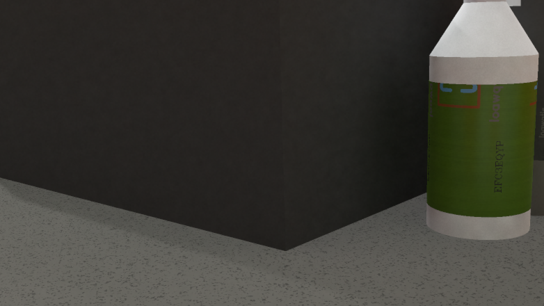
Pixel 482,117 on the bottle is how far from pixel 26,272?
Around 28.7 cm.

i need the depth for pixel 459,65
Around 40.8 cm.

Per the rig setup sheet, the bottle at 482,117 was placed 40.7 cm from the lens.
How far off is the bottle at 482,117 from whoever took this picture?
40.7 cm.

